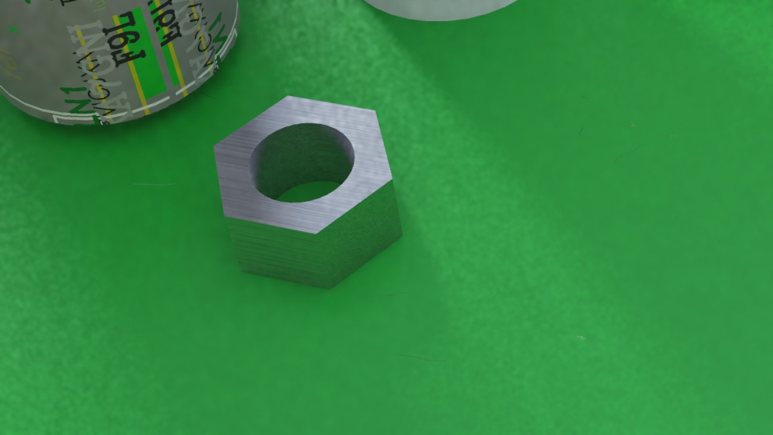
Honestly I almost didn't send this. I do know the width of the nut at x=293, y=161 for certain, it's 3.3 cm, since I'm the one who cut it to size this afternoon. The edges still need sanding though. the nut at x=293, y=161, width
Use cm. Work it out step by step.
Actual size ~ 3.3 cm (from the question)
So the width is 3.3 cm.
